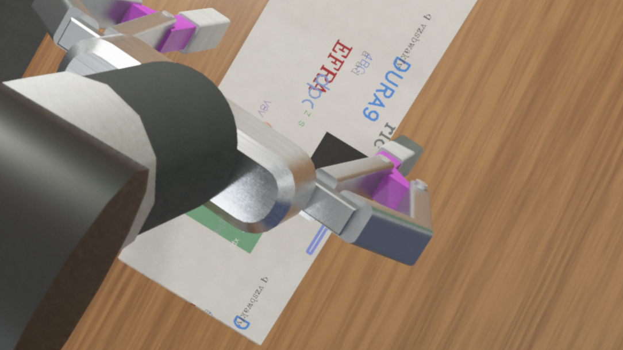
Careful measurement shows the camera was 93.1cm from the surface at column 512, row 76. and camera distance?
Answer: That's 93.1cm.
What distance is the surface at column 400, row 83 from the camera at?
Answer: 59.3cm from the camera.
